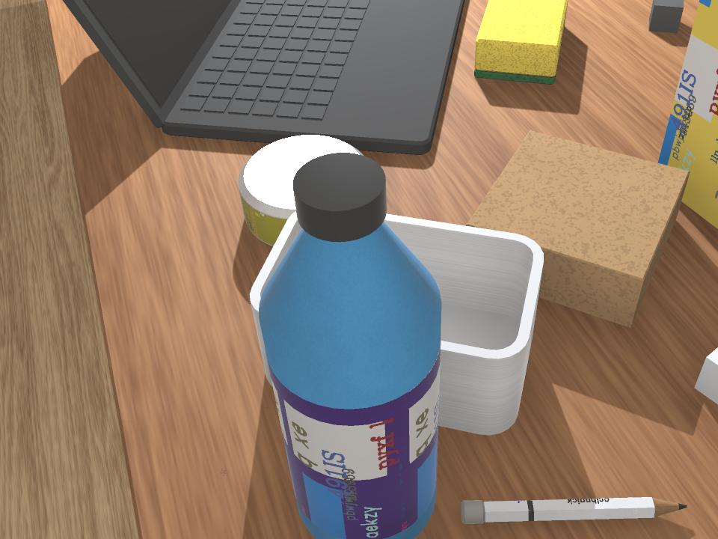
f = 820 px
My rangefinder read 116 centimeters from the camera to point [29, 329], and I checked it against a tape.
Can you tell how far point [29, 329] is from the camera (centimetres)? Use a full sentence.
Along the camera's viewing axis, point [29, 329] is 116 centimeters out.
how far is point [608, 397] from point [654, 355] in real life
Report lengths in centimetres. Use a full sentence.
As the crow flies, point [654, 355] to point [608, 397] is 3 centimeters.
